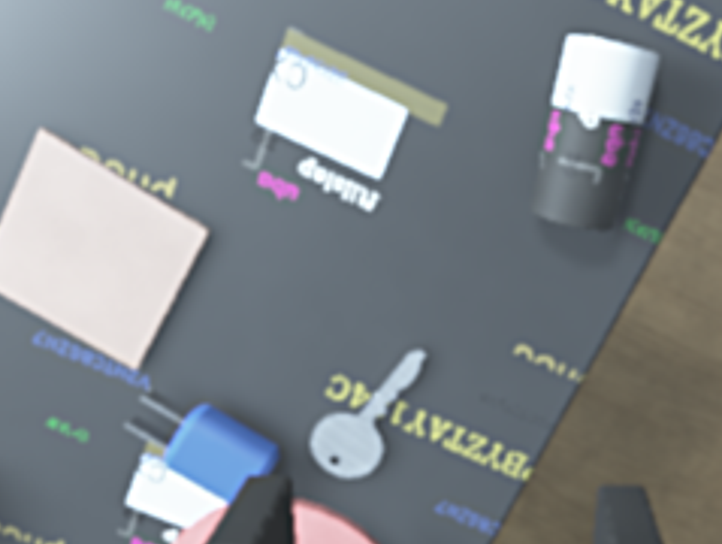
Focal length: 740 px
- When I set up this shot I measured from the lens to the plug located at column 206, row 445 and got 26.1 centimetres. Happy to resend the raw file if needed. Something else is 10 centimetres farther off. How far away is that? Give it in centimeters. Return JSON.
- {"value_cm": 36.1}
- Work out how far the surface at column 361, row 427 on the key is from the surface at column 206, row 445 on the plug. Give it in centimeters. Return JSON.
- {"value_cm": 5.2}
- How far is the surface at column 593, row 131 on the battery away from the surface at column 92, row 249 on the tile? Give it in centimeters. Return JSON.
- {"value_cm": 16.7}
